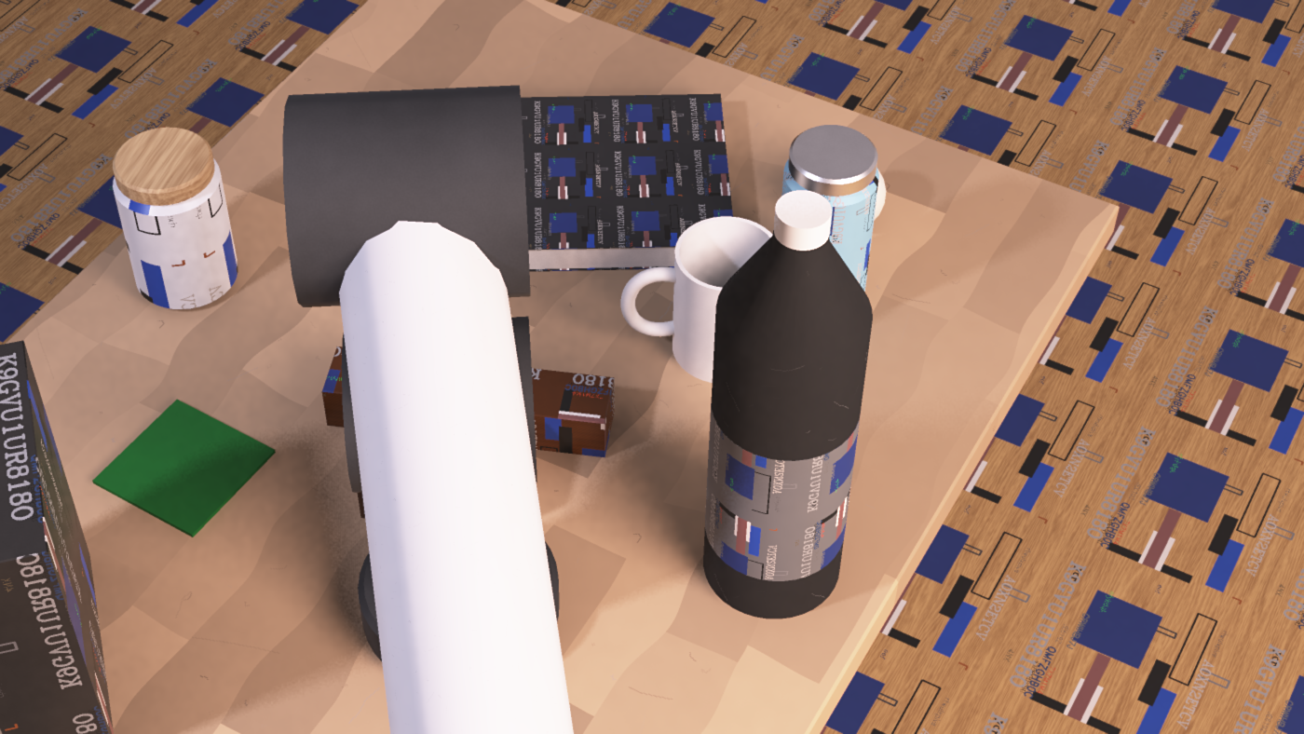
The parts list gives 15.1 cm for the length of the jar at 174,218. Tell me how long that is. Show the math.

Real size ≈ 15.1 cm, as given
No estimate is needed, so the answer is 15.1 cm.
